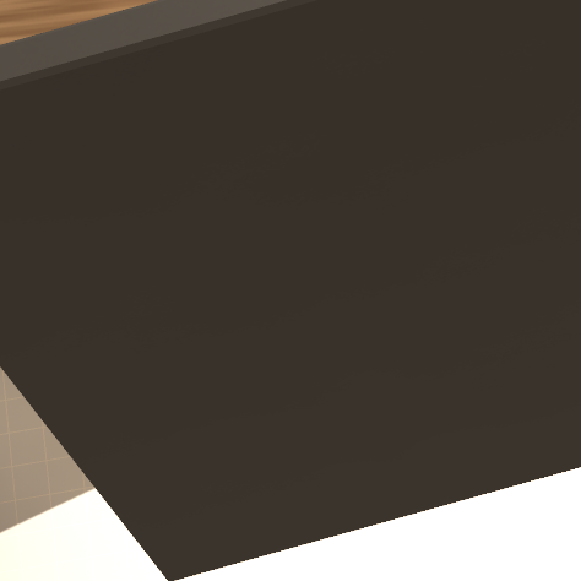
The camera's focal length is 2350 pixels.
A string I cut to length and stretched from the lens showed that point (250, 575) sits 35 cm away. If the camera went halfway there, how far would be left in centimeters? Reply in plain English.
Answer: It works out to 17.5 cm.
